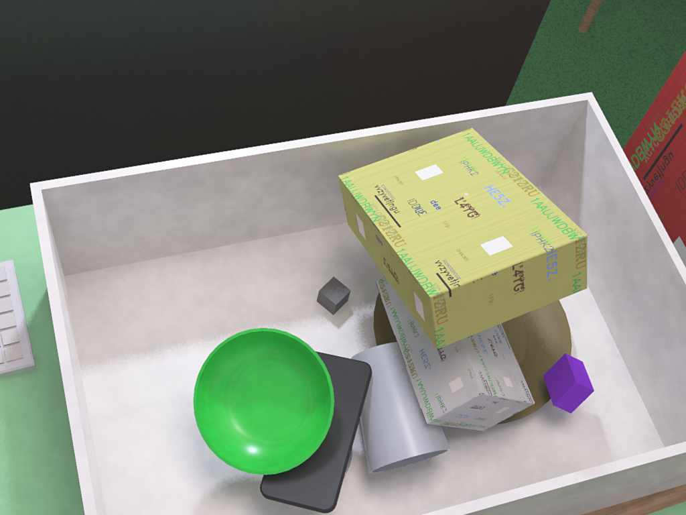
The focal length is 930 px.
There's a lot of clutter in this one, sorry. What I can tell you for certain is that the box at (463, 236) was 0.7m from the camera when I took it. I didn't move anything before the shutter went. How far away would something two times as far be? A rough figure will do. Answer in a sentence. It works out to 1.4m.
